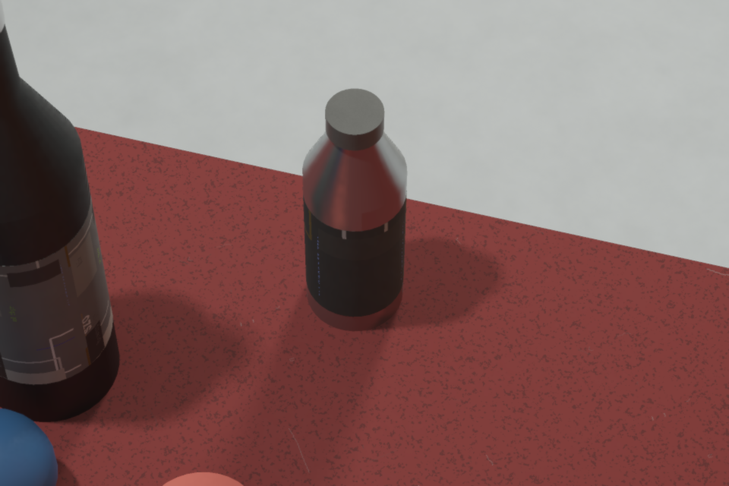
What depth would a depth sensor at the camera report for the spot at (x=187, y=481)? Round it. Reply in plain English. The distance between the lens and the spot at (x=187, y=481) is 1.04 m.
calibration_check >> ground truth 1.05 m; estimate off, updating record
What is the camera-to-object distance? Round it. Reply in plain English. The spot at (x=187, y=481) sits 1.05 m from the camera.
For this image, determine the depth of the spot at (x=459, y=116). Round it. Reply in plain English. The camera sees the spot at (x=459, y=116) at a depth of 2.11 m.
